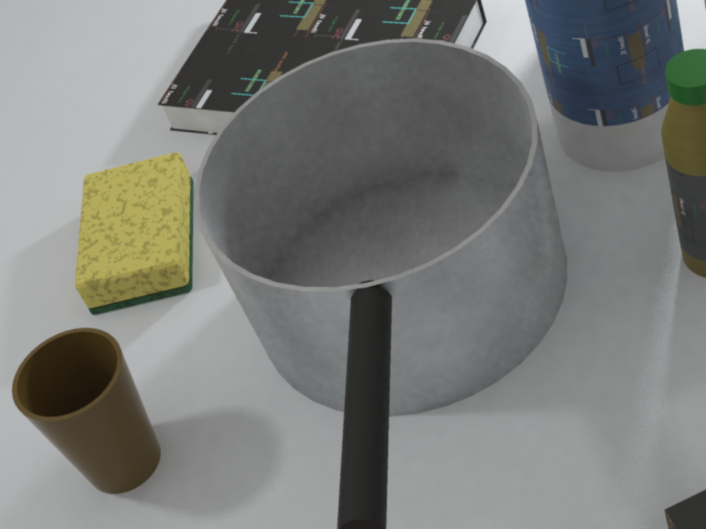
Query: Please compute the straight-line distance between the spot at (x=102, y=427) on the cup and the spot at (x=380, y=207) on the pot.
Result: I'd say 0.249 m.
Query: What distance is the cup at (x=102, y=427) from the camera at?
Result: That's 0.852 m.
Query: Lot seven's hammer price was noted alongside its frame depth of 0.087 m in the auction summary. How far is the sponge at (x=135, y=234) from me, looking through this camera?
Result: It's 1.006 m away.
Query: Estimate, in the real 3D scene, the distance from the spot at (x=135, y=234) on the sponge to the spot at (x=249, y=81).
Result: Approximately 0.152 m.
